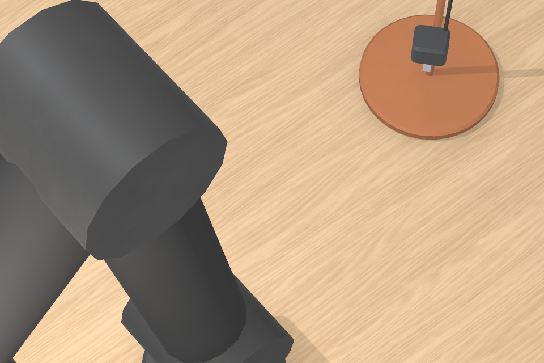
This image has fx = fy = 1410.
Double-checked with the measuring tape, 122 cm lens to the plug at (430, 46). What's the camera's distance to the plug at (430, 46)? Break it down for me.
Depth = 122.0 cm (your figure)
Answer: 122.0 cm
